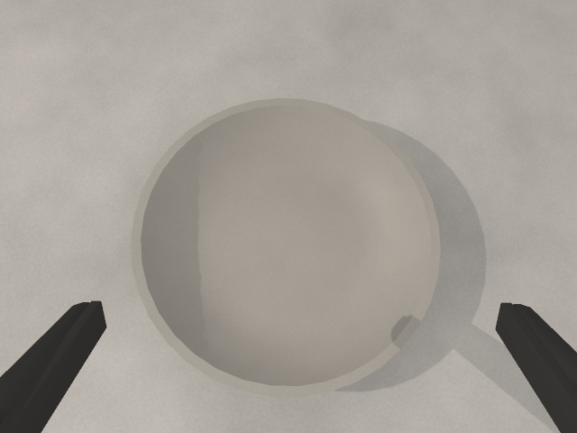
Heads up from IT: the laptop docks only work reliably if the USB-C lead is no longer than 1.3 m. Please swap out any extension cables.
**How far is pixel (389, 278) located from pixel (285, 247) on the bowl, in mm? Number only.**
37

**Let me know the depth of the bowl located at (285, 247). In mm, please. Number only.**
156

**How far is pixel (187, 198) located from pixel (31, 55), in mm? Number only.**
93

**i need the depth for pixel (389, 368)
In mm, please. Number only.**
149

